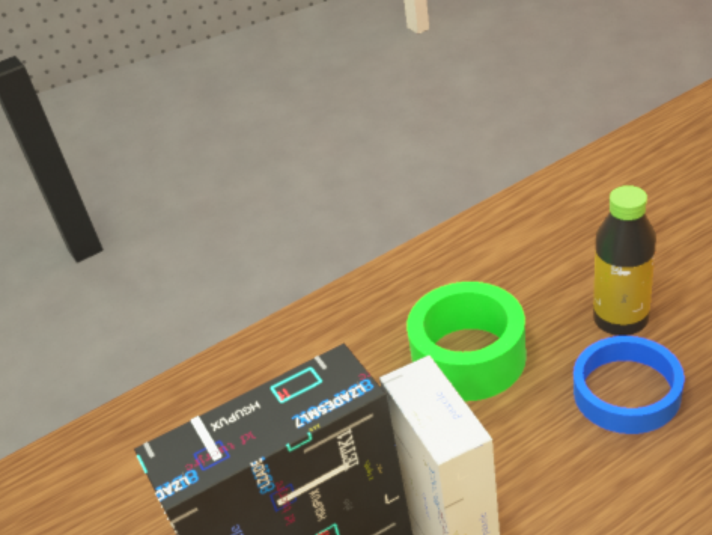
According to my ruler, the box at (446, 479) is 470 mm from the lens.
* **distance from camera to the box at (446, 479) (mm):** 470
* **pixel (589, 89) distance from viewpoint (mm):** 1991
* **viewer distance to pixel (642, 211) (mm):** 634
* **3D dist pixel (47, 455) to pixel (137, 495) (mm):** 86
